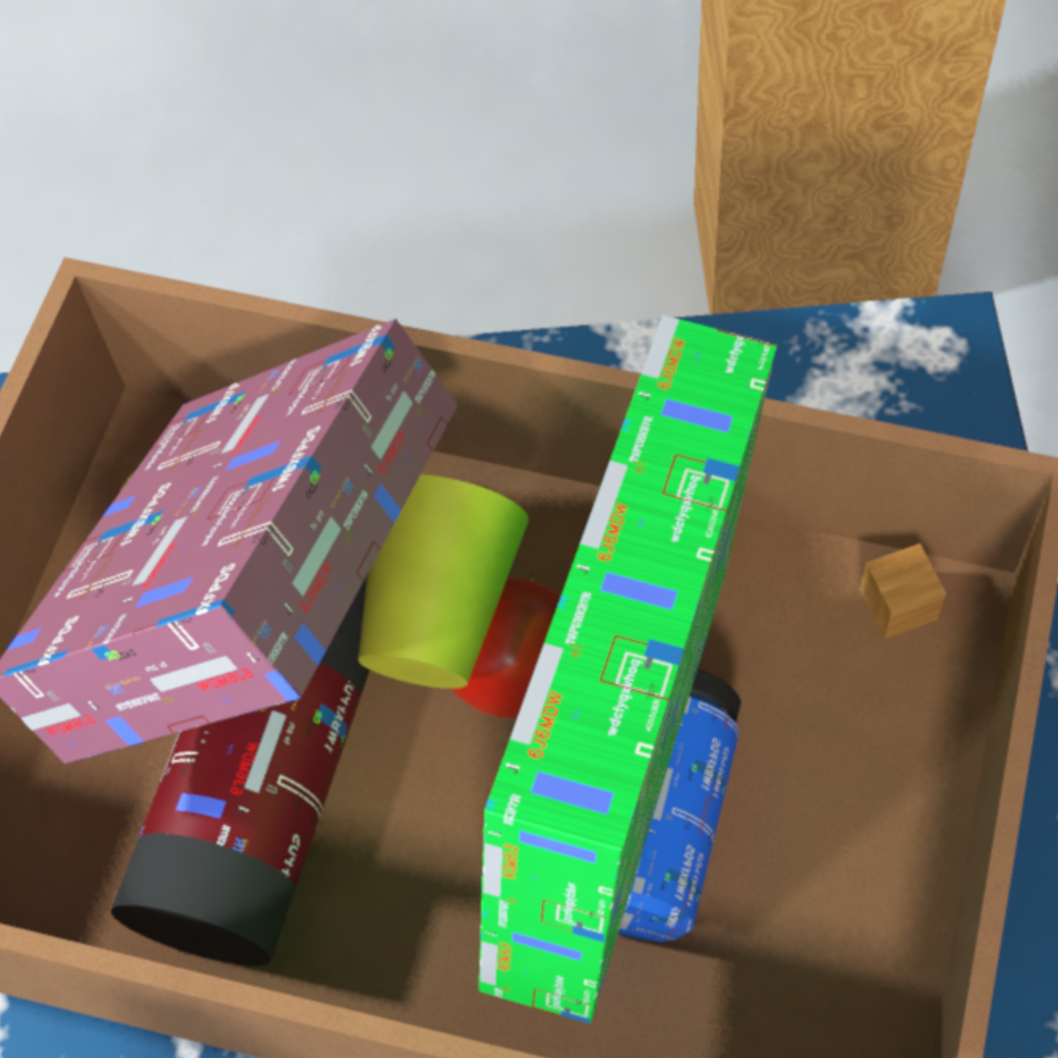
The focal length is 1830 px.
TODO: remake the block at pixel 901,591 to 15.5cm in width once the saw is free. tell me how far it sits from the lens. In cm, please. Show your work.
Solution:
Real size ≈ 4.4 cm
Edges: (867, 604), (936, 577)
Size in the image = √((936 - 867)² + (604 - 577)²) = 74 px
Depth = focal length · real size / size in the image = 1830 · 4.4 / 74 = 108.8 cm
